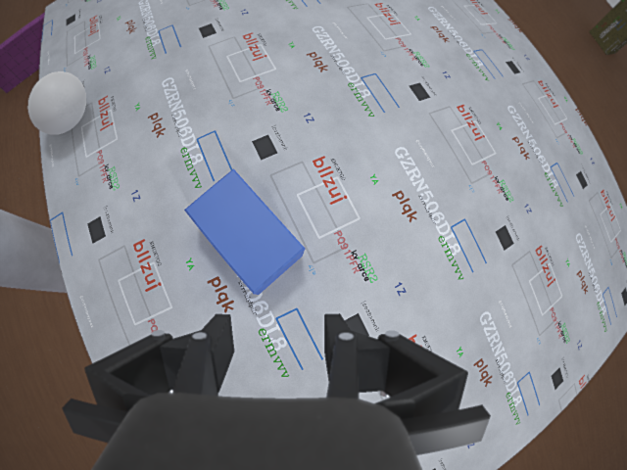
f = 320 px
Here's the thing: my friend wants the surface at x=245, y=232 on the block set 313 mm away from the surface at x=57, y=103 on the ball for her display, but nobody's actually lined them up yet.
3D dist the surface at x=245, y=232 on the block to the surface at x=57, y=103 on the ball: 229 mm
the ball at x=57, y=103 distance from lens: 216 mm
